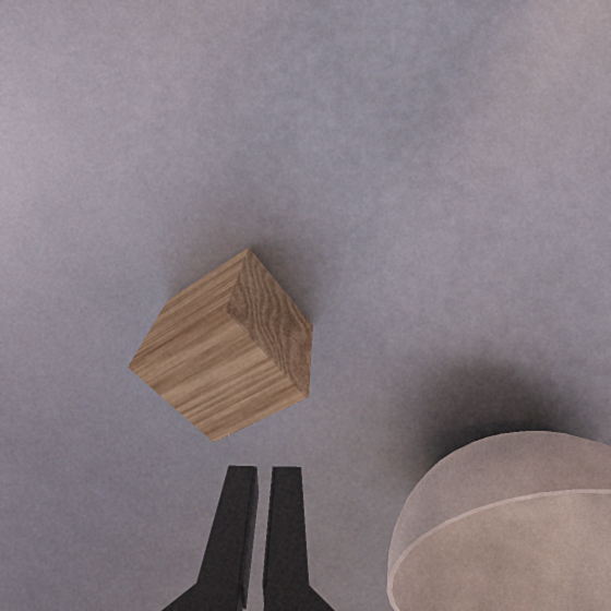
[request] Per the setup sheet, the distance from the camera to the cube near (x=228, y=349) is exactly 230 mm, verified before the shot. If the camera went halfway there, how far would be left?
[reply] That would be 115 mm.
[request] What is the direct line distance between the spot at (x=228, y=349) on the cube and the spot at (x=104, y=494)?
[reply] It comes to 295 mm.
